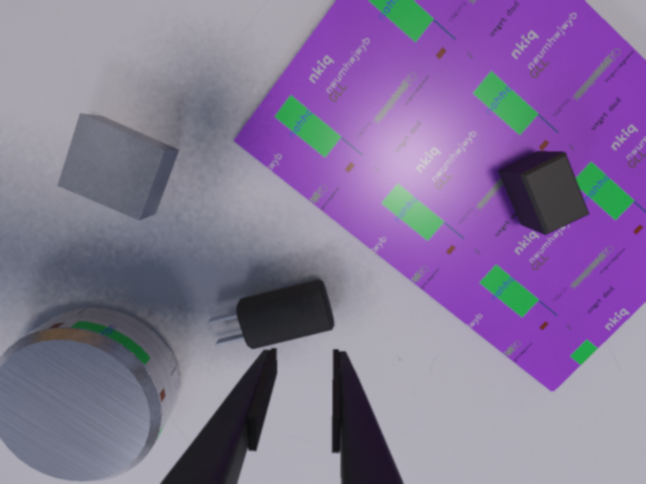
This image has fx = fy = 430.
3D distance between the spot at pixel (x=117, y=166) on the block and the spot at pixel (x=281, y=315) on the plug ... 0.103 m
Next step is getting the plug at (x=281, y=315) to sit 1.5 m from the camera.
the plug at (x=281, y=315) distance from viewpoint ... 0.214 m
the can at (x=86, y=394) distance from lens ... 0.206 m
